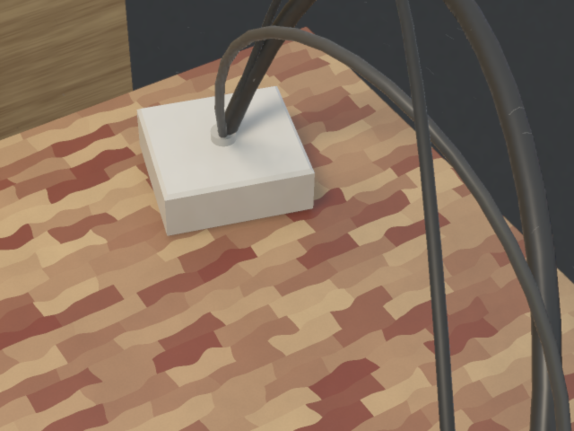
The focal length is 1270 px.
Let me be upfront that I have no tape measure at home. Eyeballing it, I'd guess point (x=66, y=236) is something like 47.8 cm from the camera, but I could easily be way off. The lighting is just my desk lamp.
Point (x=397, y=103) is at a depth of 42.3 cm.
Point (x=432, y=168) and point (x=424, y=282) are 28 cm apart.
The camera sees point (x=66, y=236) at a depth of 66.5 cm.
